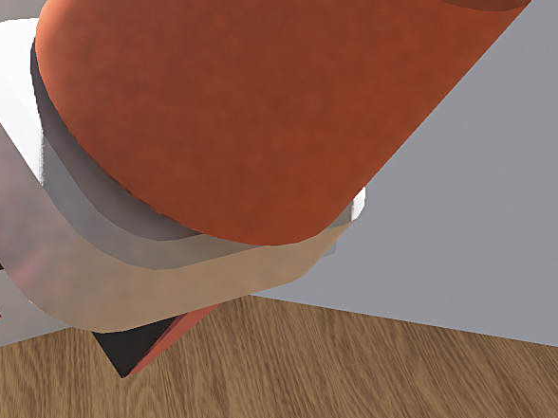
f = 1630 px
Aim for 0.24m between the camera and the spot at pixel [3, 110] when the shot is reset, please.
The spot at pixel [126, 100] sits 0.262m from the camera.
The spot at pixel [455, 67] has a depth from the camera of 0.259m.
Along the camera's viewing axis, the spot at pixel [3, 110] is 0.273m out.
